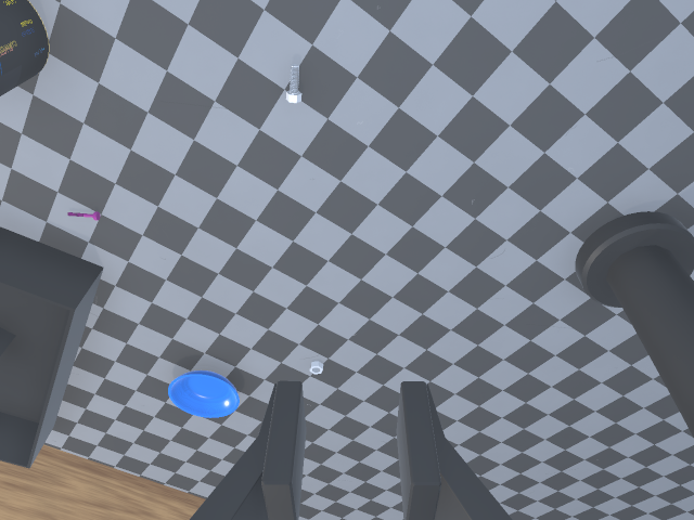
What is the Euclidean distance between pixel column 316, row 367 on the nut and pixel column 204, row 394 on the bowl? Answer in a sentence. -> A straight line from pixel column 316, row 367 on the nut to pixel column 204, row 394 on the bowl would be 138 millimeters long.
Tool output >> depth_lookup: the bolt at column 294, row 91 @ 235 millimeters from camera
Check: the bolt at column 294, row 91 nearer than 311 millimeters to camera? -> Yep.
